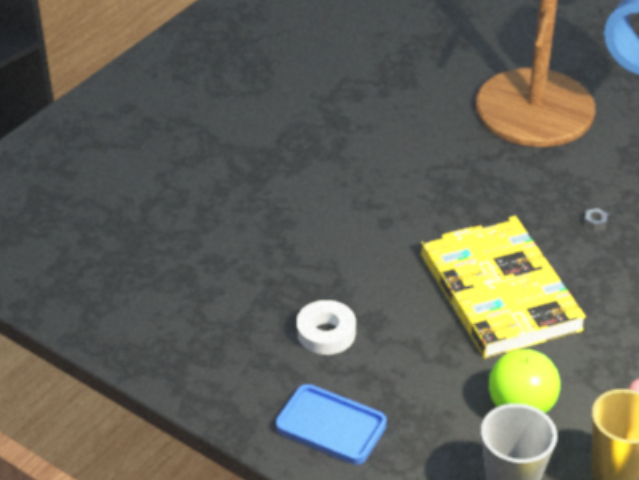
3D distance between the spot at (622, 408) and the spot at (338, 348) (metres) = 0.33
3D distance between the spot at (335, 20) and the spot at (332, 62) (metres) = 0.1
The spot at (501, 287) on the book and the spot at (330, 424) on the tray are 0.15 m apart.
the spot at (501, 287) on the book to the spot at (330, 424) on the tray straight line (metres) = 0.15
